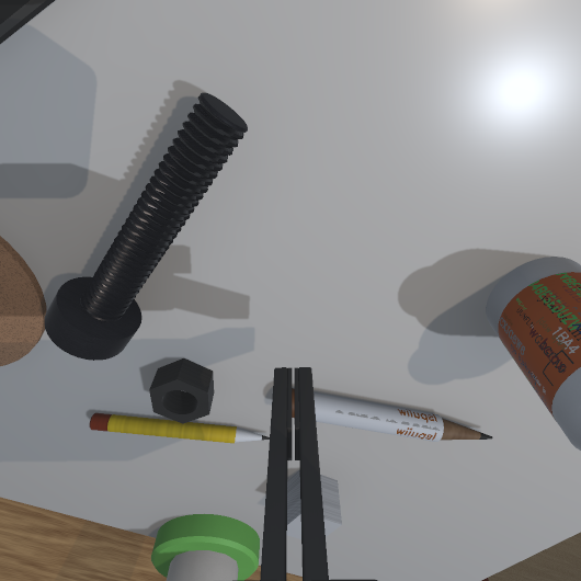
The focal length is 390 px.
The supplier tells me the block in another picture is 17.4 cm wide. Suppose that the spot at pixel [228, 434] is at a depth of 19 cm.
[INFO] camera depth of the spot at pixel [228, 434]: 19 cm.
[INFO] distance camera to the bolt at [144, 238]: 11.7 cm.
